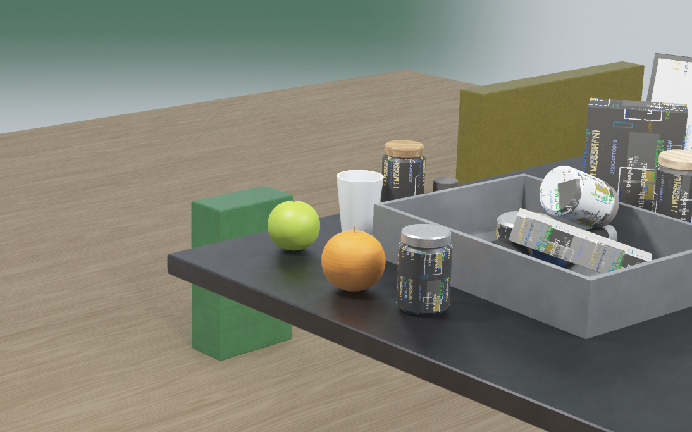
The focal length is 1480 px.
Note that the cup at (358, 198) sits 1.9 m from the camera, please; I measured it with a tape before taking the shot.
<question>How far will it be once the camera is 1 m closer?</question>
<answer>0.9 m.</answer>
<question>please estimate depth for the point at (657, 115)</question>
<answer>1.91 m.</answer>
